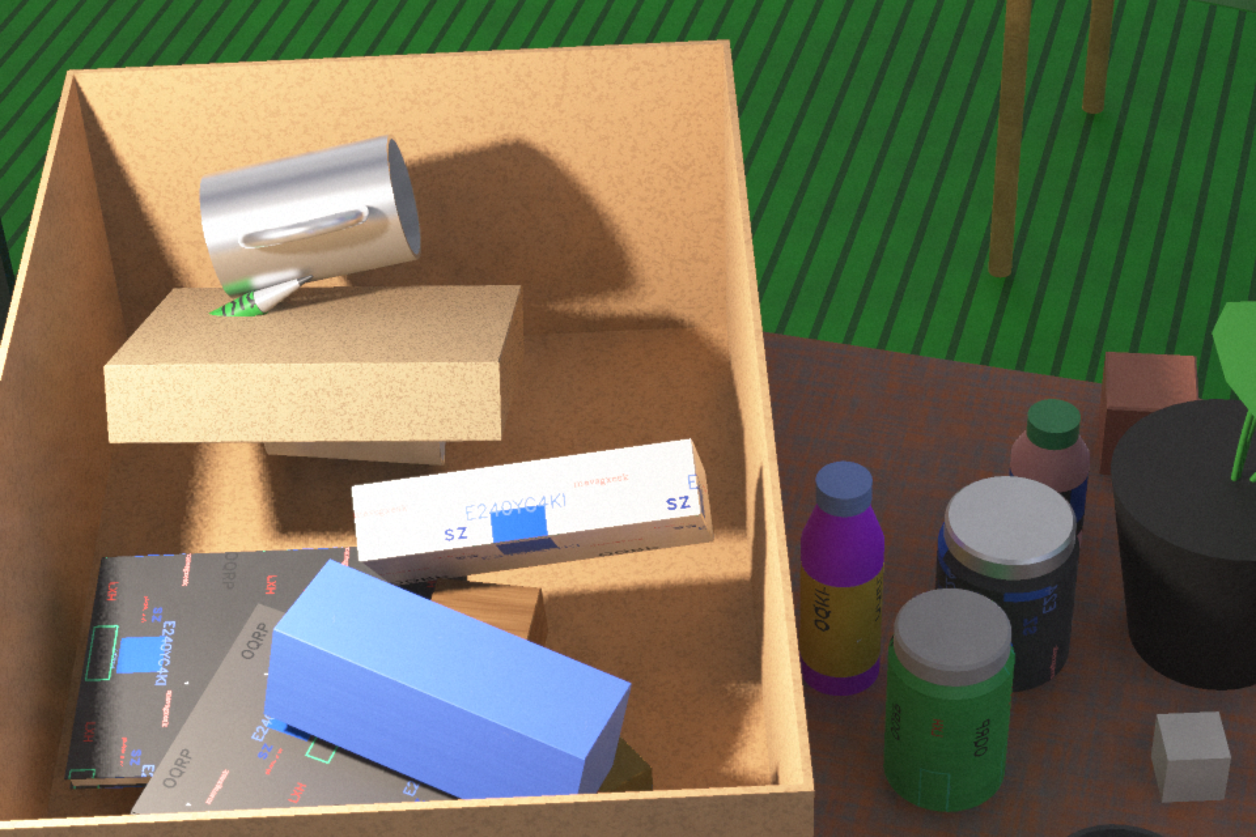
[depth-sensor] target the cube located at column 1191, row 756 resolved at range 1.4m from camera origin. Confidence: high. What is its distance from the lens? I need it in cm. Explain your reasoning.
Distance = 140.0 cm, as given
There's nothing to calculate: the depth is 140.0 cm.
